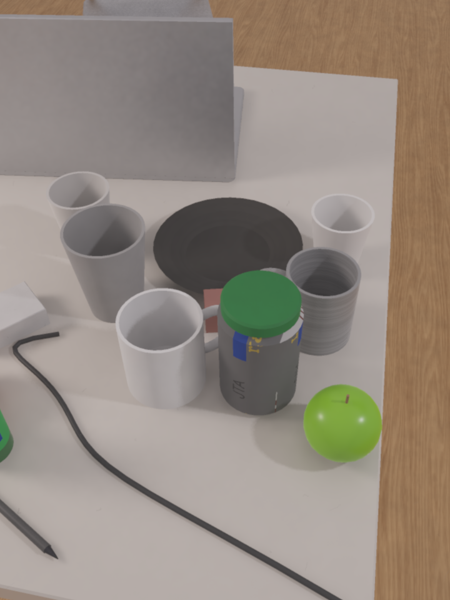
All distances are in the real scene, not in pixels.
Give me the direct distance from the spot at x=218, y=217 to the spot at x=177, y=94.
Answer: About 6 in, straight-line.
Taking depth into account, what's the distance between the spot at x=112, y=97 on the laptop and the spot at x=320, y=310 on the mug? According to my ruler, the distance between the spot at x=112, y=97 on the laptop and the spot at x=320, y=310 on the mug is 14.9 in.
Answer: Straight line: 14.9 in.
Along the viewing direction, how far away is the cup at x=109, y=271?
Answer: 25.1 in.
